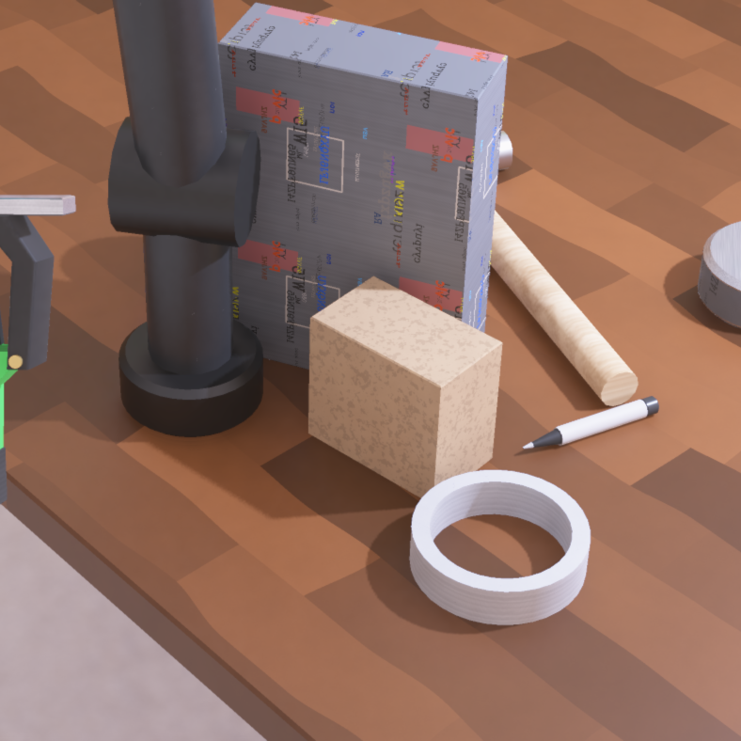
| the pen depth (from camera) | 45.2 inches |
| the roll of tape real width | 3.7 inches |
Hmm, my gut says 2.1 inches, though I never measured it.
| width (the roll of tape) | 3.7 inches |
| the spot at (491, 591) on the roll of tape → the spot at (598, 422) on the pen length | 6.7 inches |
